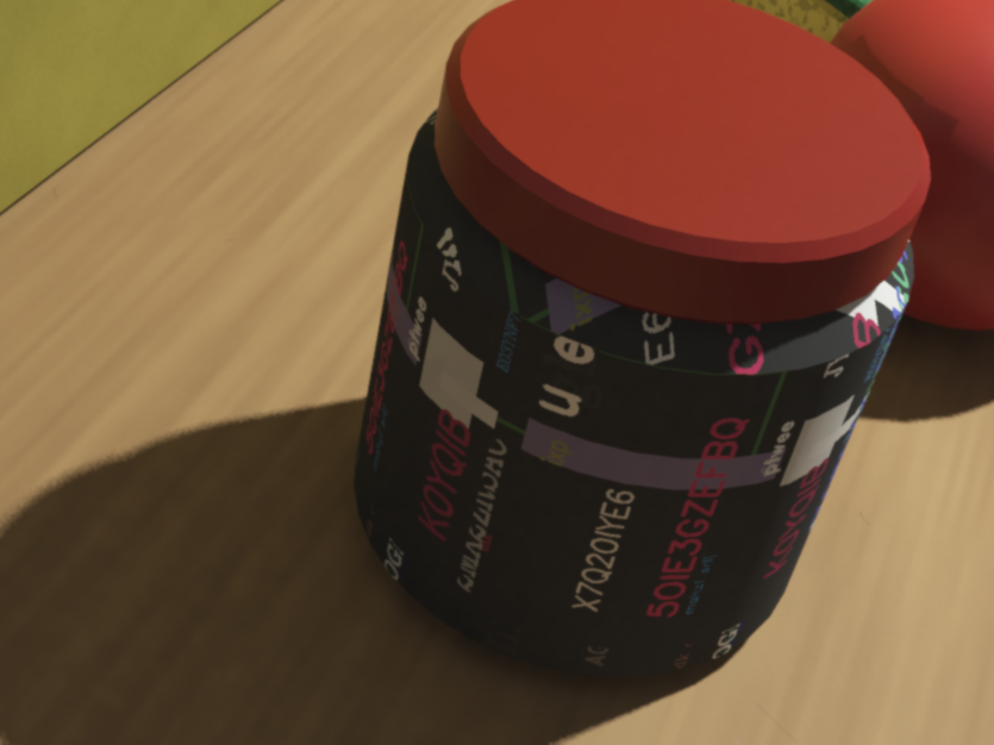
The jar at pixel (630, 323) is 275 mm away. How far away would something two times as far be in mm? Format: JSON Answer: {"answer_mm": 550}
